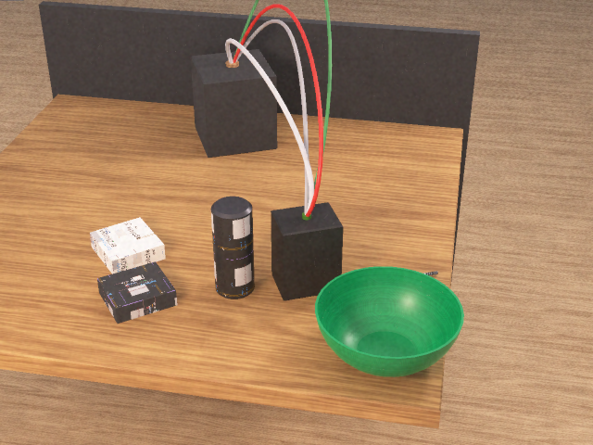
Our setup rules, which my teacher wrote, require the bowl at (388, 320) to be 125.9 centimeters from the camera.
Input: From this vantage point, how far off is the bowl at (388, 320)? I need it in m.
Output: 1.171 m
